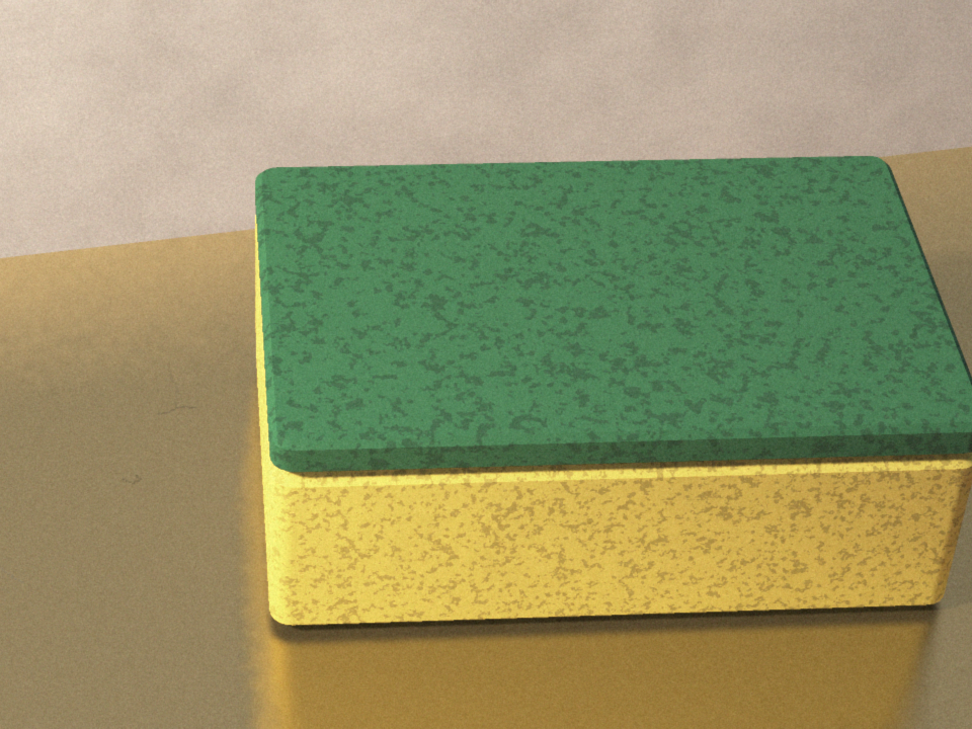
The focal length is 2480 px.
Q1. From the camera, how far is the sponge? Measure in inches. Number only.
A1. 13.8

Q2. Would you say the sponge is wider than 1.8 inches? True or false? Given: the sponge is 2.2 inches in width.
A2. true

